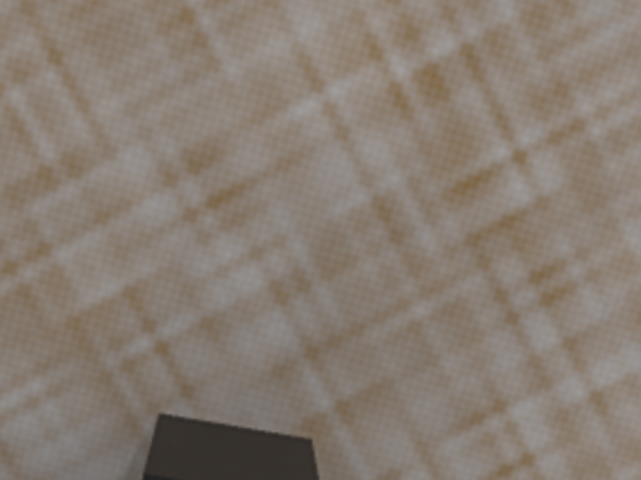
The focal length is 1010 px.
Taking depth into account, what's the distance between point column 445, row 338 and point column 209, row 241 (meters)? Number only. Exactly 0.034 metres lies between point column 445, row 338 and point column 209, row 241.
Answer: 0.034
